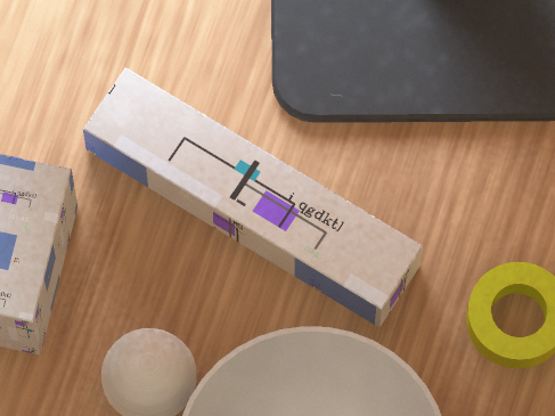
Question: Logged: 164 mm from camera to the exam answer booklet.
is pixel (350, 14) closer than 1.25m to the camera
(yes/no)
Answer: no

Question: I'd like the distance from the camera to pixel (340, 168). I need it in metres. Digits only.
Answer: 2.01

